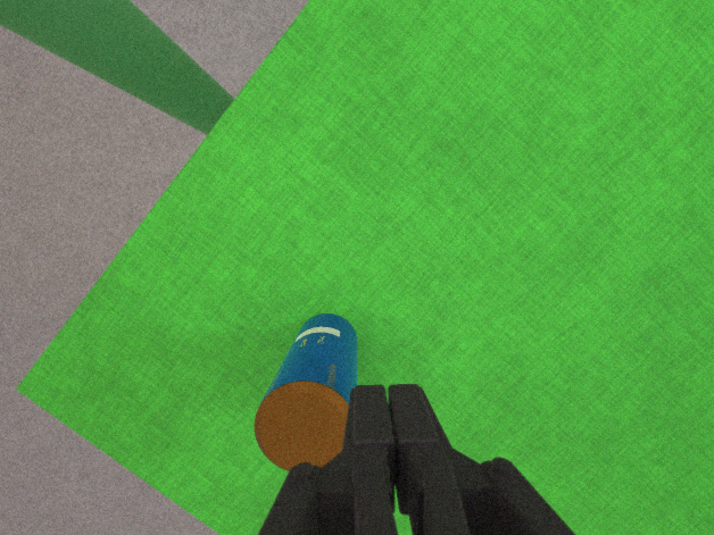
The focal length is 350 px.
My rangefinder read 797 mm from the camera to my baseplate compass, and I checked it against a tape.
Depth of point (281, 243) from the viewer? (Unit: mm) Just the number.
296

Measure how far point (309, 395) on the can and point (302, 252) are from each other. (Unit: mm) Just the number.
148

